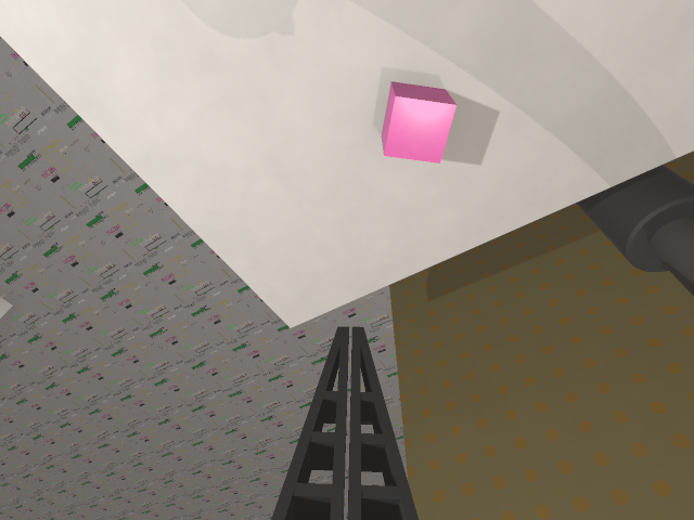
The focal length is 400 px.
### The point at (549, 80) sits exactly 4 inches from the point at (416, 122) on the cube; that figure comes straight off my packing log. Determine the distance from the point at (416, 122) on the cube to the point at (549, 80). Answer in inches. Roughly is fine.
4

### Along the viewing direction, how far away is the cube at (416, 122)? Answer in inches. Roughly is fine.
10

